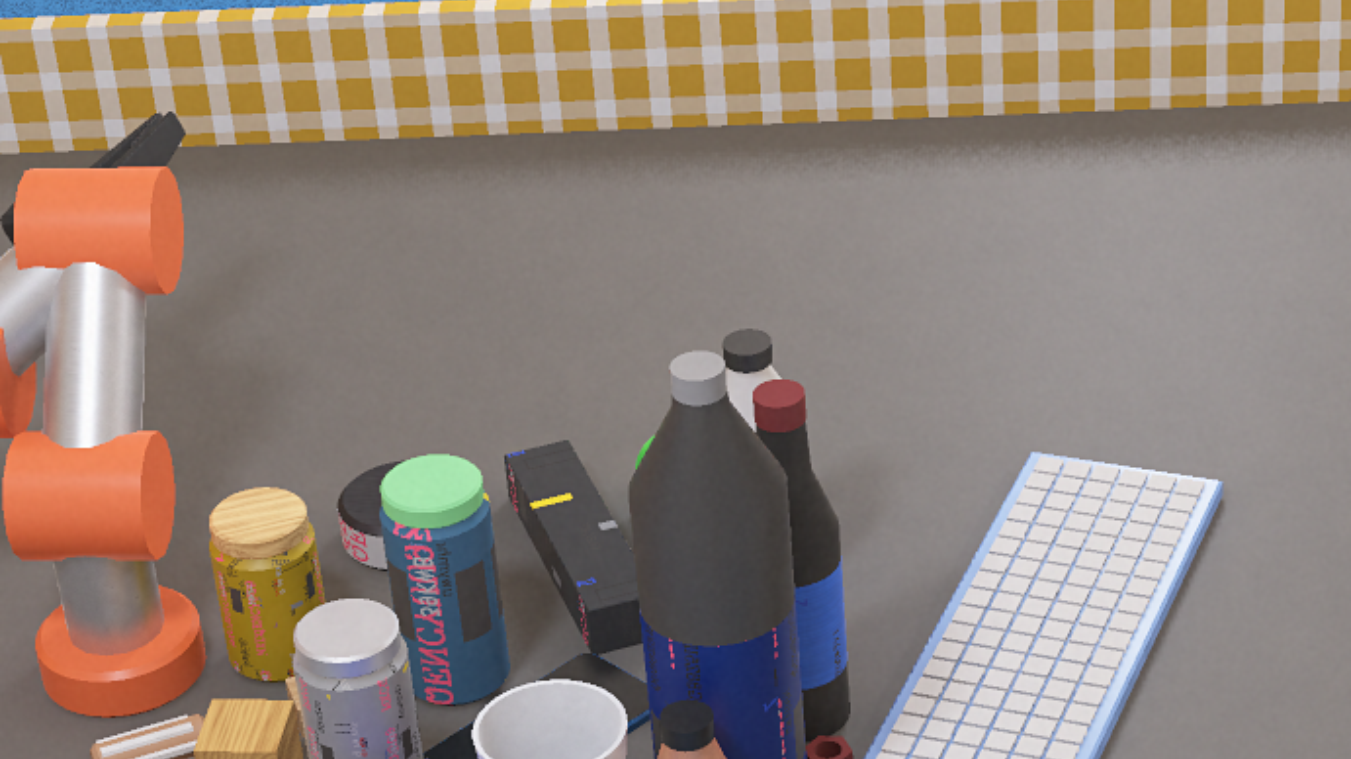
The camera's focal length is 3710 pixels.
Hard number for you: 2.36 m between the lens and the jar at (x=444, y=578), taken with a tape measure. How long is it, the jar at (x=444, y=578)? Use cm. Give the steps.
Distance from the camera ≈ 236.0 cm, as given
Opposite edges: (427, 457), (462, 703)
Apparent size = √((462 - 427)² + (703 - 457)²) = 248 px
Actual size = distance from the camera · apparent size / focal length = 236.0 · 248 / 3710 = 15.8 cm
